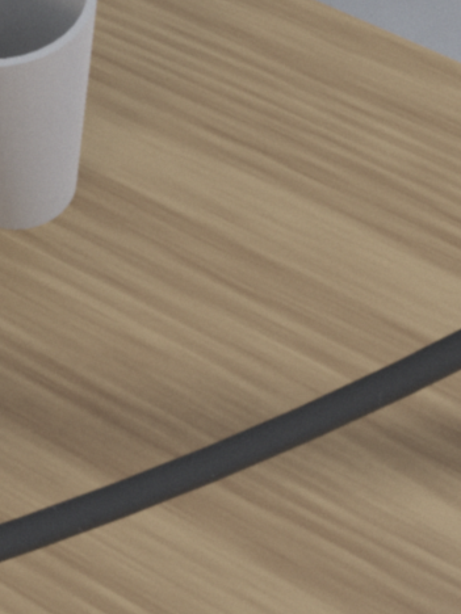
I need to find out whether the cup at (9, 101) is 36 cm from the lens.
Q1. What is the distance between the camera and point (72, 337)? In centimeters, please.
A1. roughly 43.9 cm

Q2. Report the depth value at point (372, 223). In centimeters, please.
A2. roughly 47.5 cm

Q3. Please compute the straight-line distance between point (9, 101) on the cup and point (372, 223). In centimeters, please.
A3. roughly 16 cm

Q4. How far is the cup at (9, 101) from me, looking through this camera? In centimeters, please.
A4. roughly 38.3 cm

